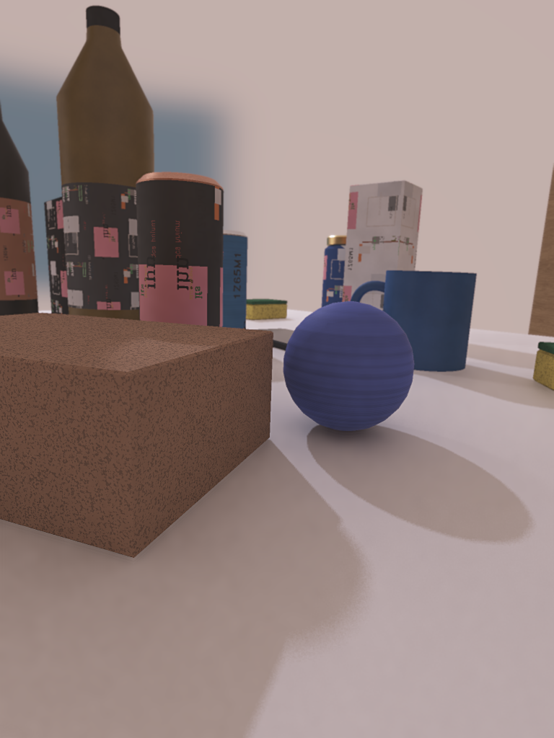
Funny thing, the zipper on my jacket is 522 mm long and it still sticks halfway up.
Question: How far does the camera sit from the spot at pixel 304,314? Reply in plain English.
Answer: The spot at pixel 304,314 sits 937 mm from the camera.

